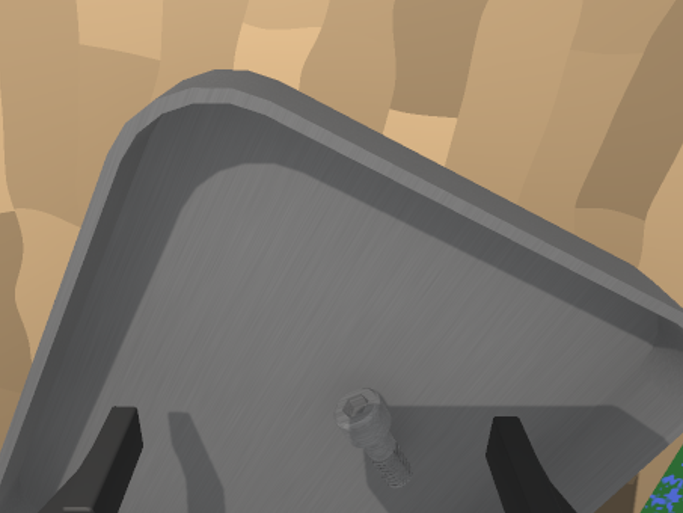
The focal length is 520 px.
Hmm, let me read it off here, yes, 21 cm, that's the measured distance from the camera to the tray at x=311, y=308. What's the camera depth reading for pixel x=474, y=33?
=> The camera is 16.7 cm from pixel x=474, y=33.
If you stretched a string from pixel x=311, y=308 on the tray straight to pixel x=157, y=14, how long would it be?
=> It comes to 12 cm.
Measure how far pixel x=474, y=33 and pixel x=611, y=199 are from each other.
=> Straight line: 8.1 cm.
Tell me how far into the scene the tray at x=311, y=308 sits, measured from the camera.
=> The depth is 21 cm.
